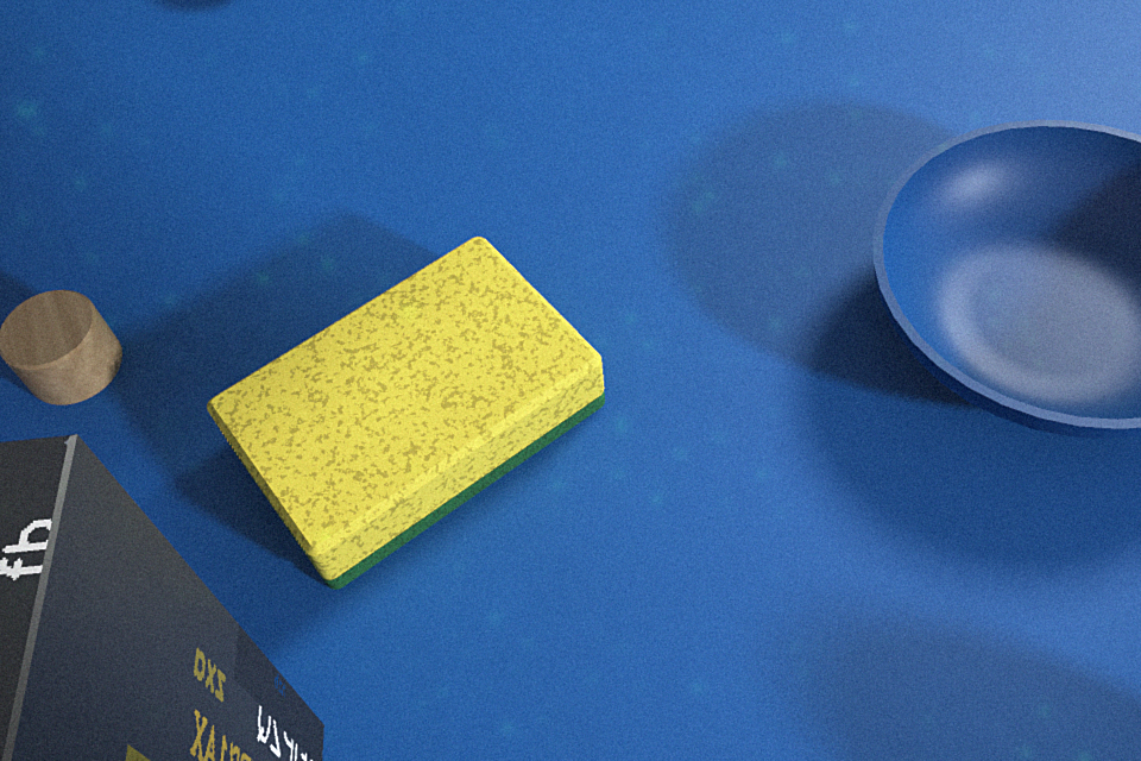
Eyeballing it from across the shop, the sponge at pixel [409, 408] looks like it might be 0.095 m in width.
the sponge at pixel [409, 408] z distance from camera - 0.332 m
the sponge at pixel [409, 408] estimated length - 0.102 m
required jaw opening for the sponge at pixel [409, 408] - 0.069 m
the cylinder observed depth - 0.359 m
